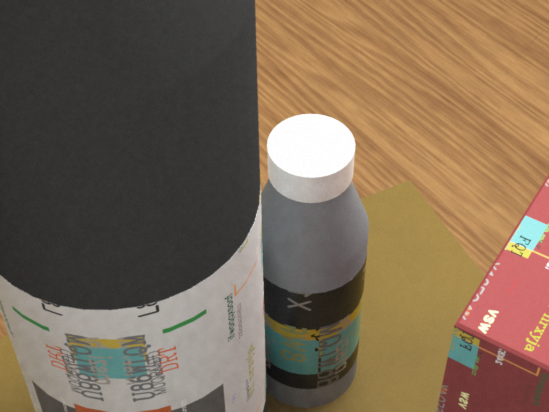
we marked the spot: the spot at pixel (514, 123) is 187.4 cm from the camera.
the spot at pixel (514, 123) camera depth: 187.4 cm
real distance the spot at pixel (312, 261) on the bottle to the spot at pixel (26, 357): 13.8 cm
